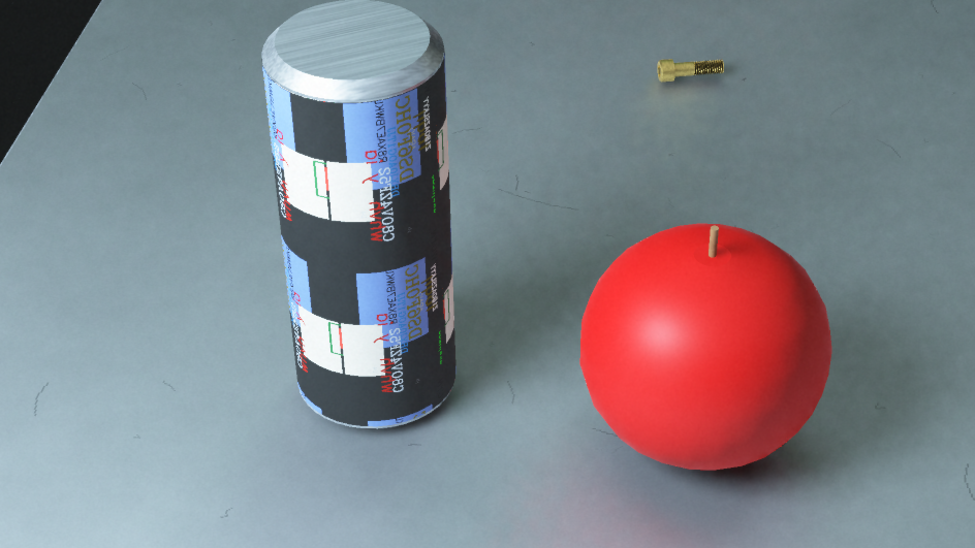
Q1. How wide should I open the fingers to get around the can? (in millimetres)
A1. 52 millimetres

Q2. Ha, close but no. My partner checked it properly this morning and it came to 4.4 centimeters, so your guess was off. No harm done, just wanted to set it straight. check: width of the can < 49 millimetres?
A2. yes

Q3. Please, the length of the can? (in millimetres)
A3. 118 millimetres

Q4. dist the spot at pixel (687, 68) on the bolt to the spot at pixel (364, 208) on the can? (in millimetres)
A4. 222 millimetres

